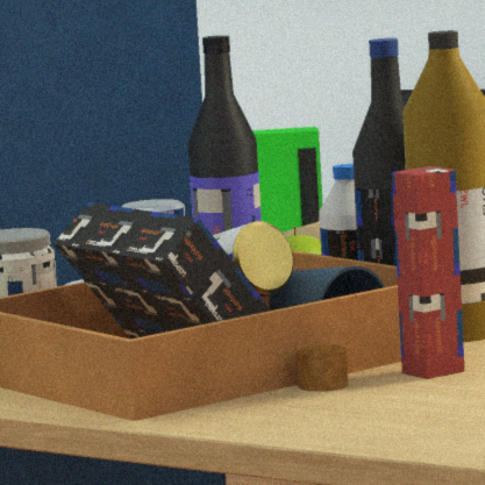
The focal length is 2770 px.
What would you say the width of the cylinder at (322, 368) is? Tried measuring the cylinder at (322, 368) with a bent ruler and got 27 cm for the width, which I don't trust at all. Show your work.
Distance from the camera ≈ 263.3 cm
Edge pixels: (298, 369), (347, 366)
Apparent size = √((347 − 298)² + (369 − 366)²) = 49 px
Real size = distance from the camera × apparent size ÷ focal length = 263.3 × 49 ÷ 2770 = 4.7 cm
